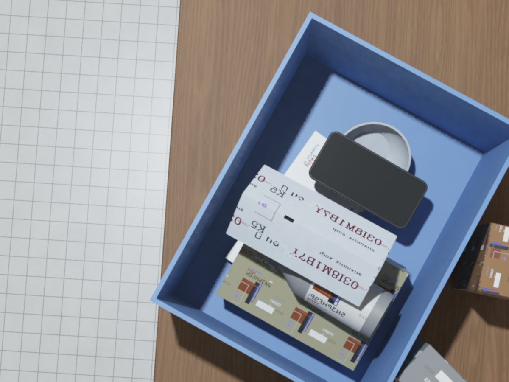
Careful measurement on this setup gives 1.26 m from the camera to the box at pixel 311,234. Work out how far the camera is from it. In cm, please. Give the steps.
Depth ≈ 126.0 cm (as stated)
No estimate is needed, so the answer is 126.0 cm.
